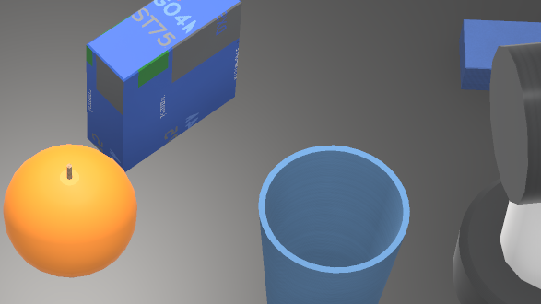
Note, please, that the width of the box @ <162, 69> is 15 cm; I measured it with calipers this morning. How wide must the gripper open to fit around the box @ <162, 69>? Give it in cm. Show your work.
True size: about 15.0 cm (as stated)
So the width is 15.0 cm.
